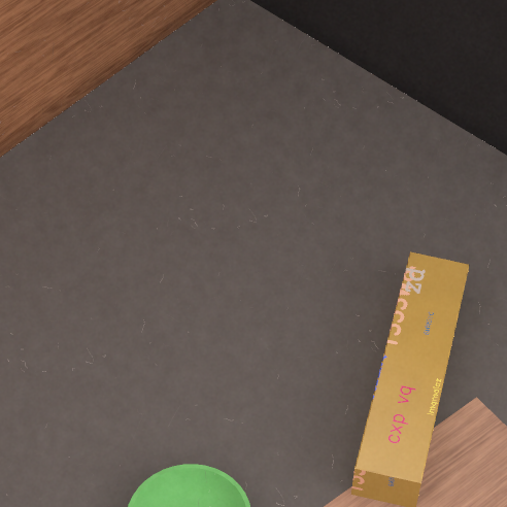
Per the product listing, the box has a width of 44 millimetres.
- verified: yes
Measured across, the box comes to 44 millimetres.
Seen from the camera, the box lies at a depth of 919 millimetres.
